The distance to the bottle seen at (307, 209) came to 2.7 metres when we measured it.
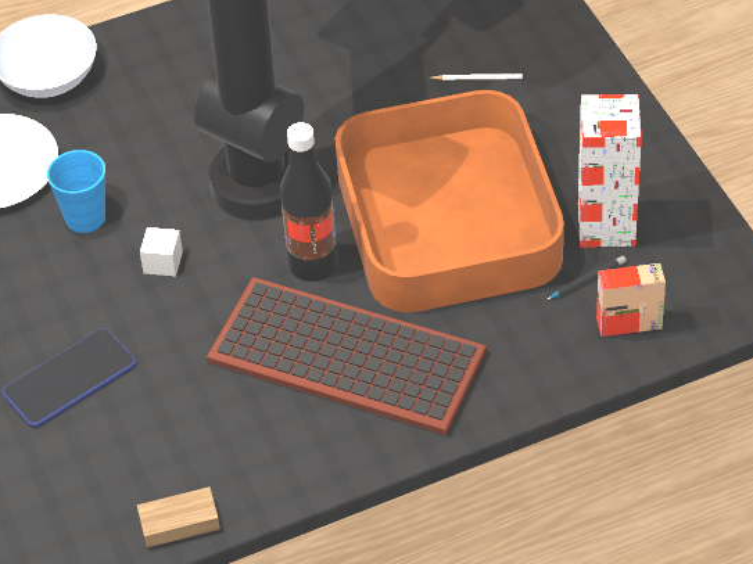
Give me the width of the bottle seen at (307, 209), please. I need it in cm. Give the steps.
Depth = 270.0 cm (from the question)
Edges: (281, 204), (332, 199)
Span in pixels = √((332 - 281)² + (204 - 199)²) = 51 px
Focal length ≈ 2340 px
True span = depth × span in pixels / focal length = 270.0 × 51 / 2340 = 5.9 cm
